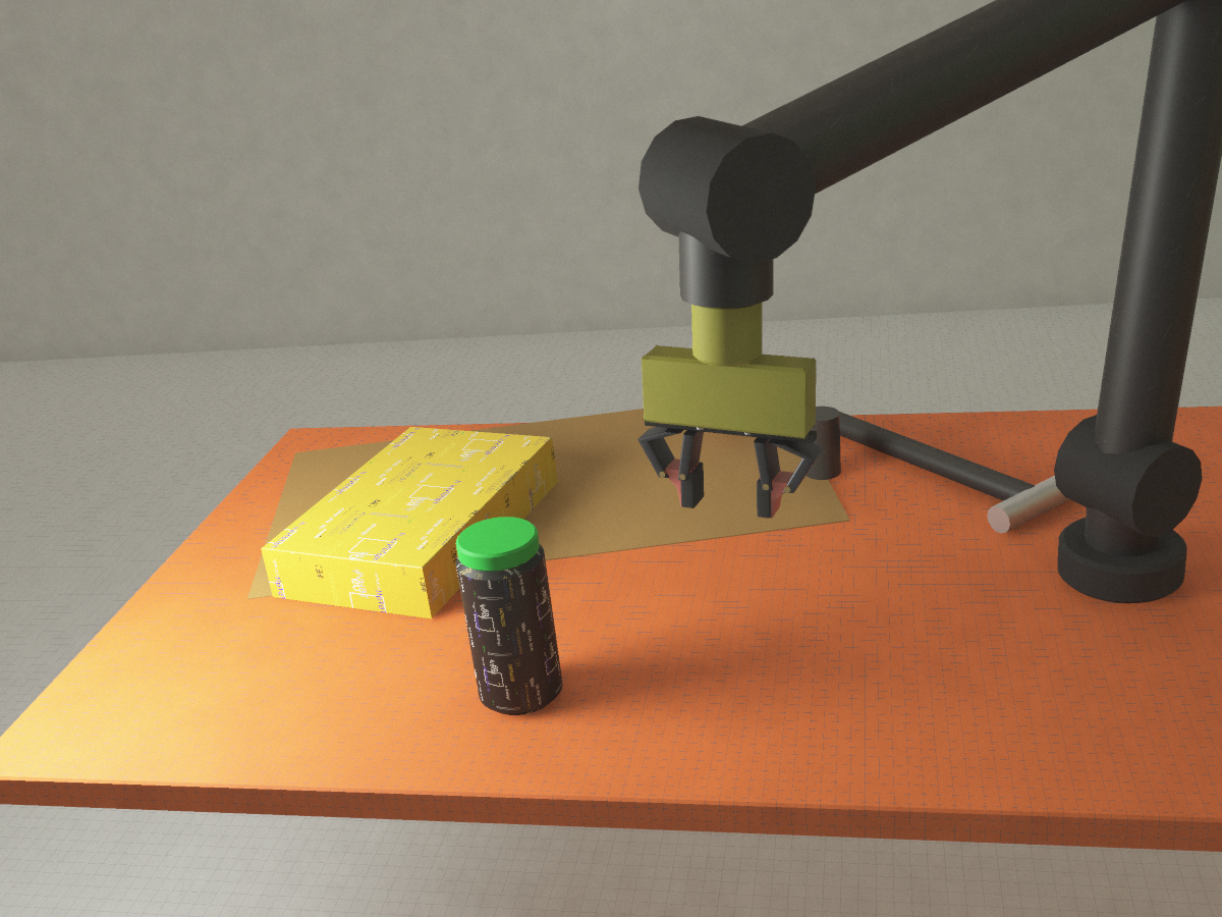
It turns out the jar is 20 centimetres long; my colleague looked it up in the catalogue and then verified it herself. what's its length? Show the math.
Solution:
Actual size = 20.0 cm, as given
Answer: 20.0 cm
